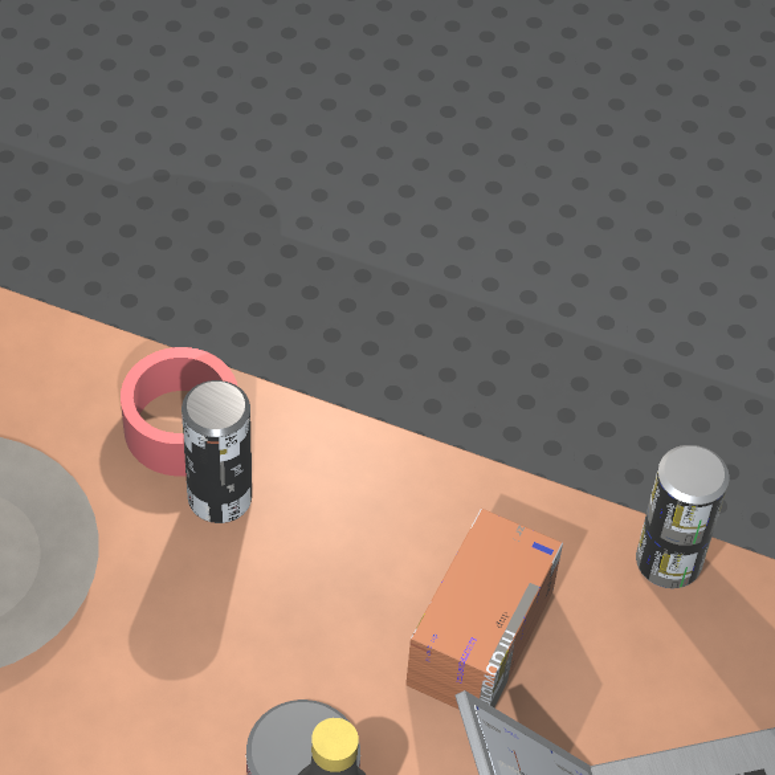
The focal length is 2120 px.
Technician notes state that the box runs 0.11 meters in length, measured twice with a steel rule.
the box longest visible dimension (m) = 0.11
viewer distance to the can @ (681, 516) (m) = 1.19
